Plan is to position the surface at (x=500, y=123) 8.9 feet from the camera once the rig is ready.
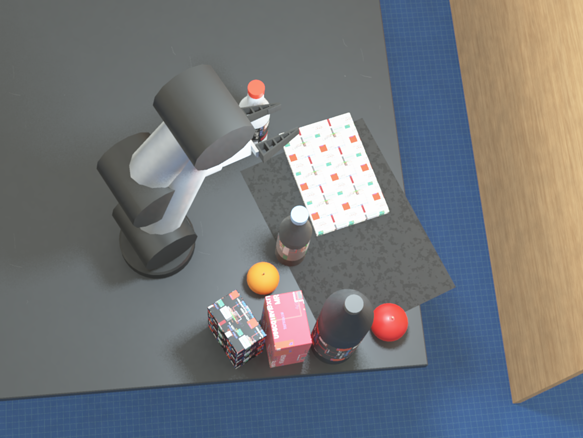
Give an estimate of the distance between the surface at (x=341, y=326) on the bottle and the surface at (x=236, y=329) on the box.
about 0.7 feet
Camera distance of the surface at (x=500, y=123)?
about 8.3 feet
